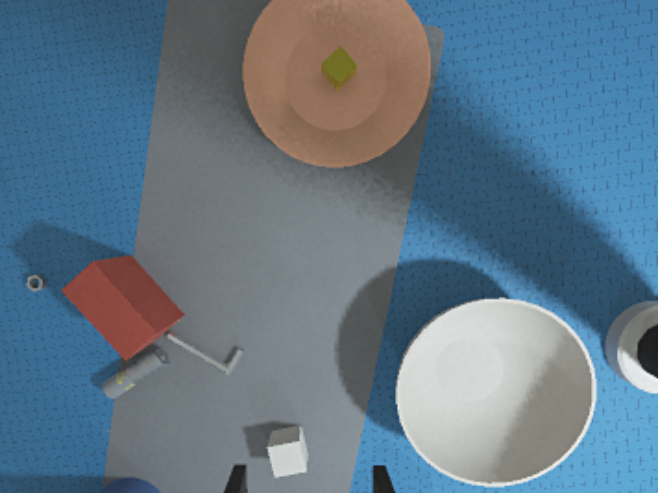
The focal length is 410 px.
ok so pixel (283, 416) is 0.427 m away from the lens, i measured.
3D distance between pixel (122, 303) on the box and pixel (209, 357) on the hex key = 0.112 m.
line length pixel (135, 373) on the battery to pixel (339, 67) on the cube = 0.361 m.
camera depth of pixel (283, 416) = 0.427 m.
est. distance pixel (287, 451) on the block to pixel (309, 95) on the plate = 0.354 m.
